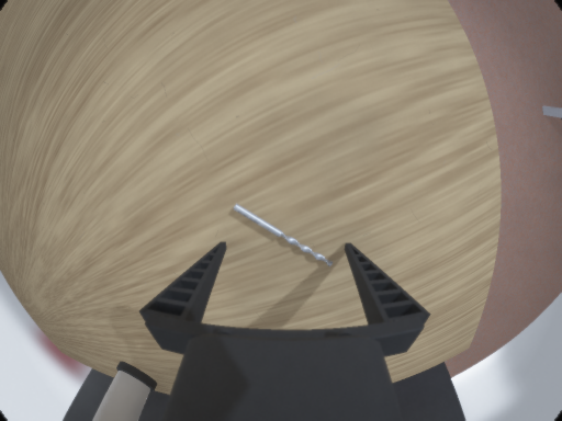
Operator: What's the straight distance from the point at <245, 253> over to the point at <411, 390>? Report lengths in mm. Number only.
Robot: 518
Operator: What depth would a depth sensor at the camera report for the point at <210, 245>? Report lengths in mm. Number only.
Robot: 125
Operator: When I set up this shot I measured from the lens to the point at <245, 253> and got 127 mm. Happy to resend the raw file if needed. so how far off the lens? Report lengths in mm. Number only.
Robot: 127
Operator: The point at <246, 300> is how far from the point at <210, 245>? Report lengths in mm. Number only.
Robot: 51
